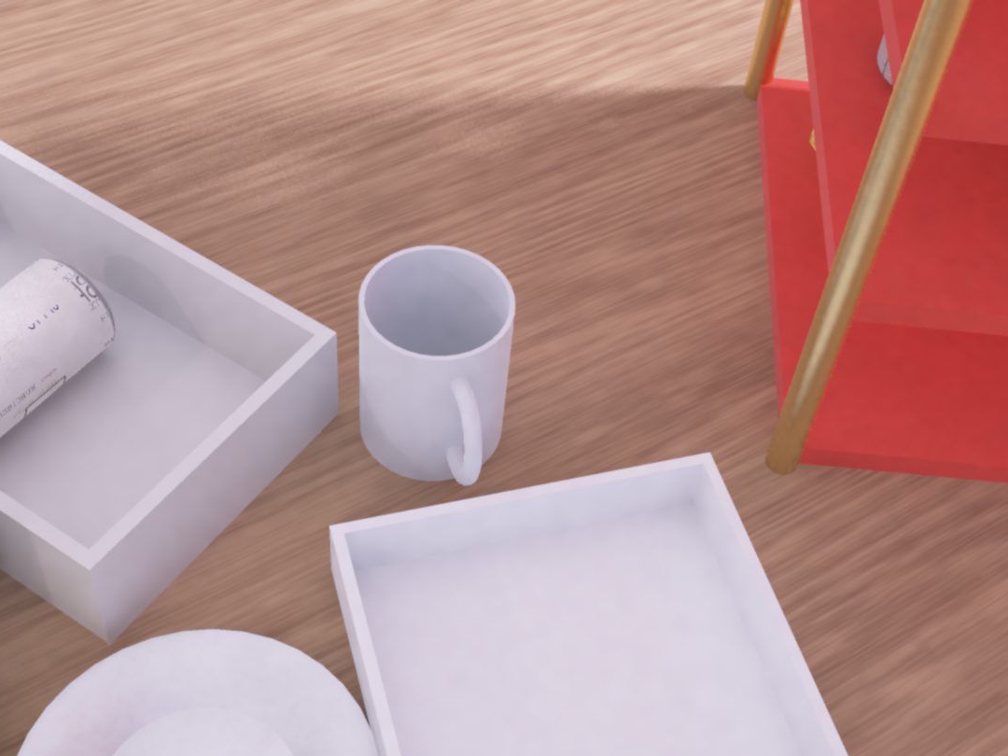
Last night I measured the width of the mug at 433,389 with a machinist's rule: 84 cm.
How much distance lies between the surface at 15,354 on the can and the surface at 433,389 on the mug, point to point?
It's about 242 mm.
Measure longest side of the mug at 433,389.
around 139 mm
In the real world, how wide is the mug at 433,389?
I think there's been a mix-up: it looks like 84 mm, not 84 cm.
